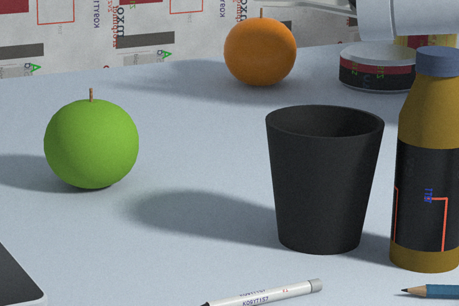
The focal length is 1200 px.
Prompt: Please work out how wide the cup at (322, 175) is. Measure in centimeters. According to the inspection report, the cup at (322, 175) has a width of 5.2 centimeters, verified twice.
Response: 5.2 centimeters.

